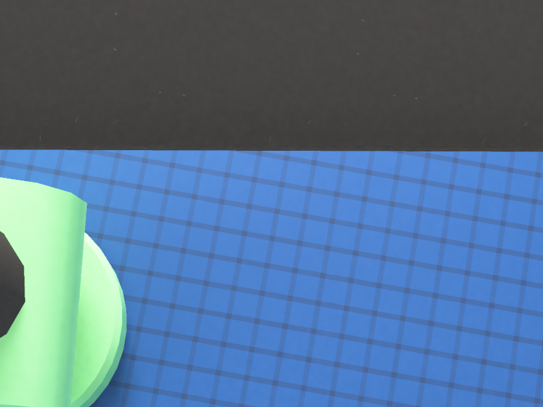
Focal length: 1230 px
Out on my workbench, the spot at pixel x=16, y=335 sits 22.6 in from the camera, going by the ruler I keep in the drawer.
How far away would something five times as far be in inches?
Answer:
113 in.
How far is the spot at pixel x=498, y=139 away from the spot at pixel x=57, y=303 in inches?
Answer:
Around 14.4 in.
